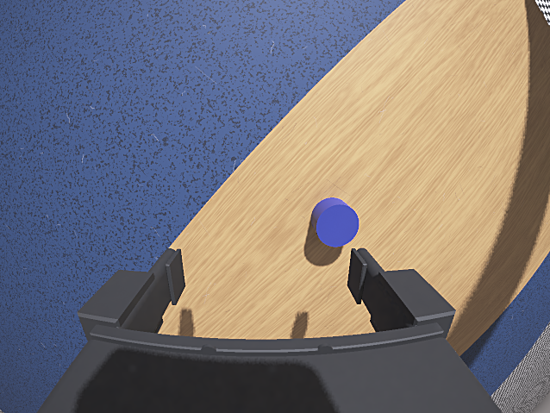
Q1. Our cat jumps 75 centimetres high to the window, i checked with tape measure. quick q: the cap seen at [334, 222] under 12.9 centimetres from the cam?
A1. no

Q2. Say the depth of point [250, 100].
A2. That's 19.4 centimetres.

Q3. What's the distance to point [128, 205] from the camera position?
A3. The depth is 20.8 centimetres.

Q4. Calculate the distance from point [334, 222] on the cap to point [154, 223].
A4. I get 14.1 centimetres.

